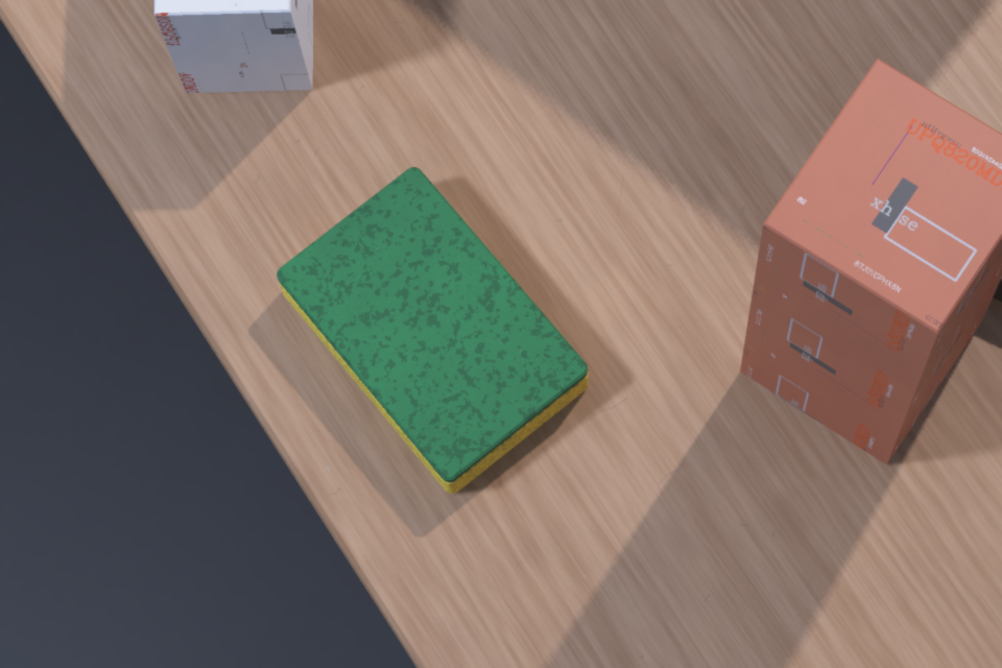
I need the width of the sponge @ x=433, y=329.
7.5 cm
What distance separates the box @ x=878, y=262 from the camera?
97 cm
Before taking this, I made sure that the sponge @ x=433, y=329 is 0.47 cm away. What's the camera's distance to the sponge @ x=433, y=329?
It looks closer to 114.2 cm, so I'd double-check that 0.47 cm.
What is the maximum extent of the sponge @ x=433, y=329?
11.6 cm
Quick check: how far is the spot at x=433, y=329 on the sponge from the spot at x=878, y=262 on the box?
23.3 cm
